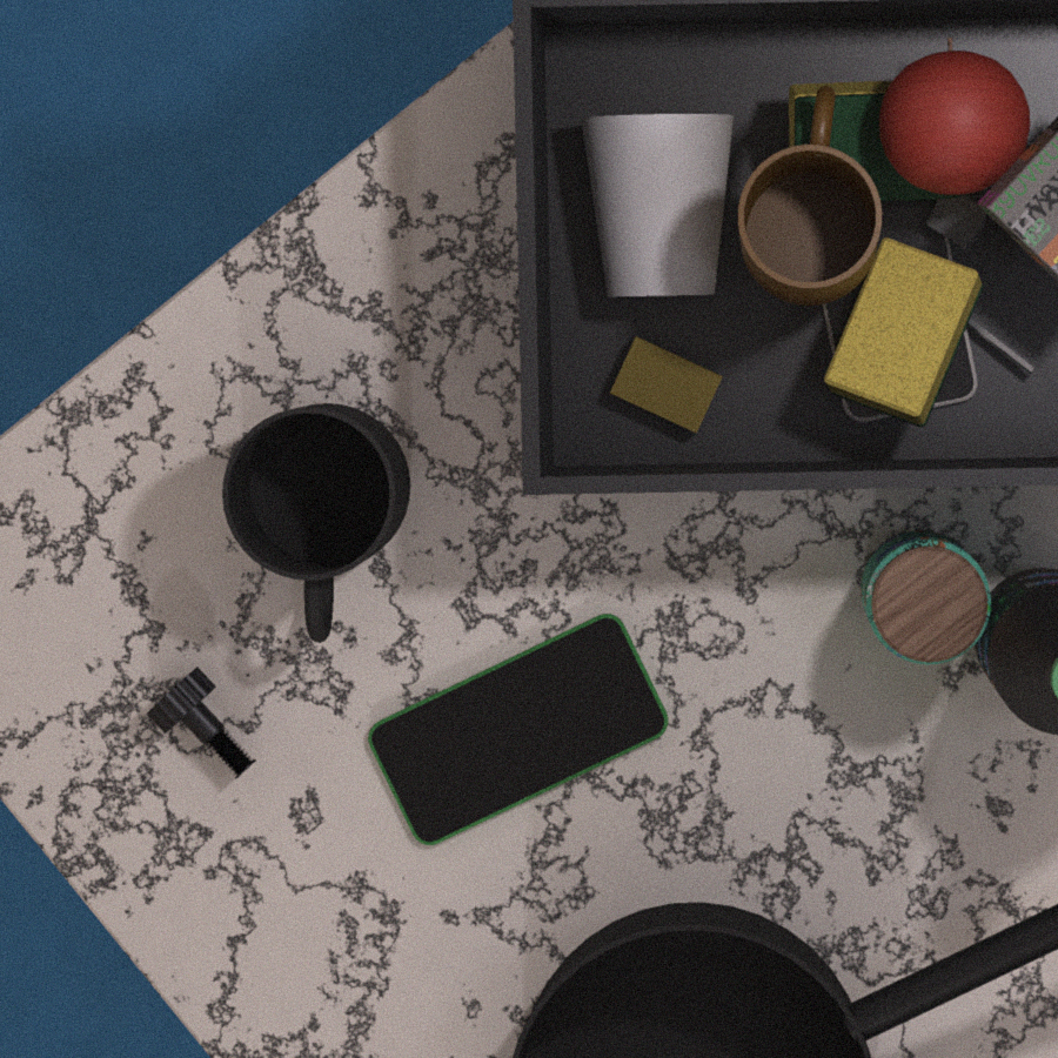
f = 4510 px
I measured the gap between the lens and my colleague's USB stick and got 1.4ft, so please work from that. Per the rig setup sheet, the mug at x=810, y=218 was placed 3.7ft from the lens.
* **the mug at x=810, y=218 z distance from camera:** 3.7ft
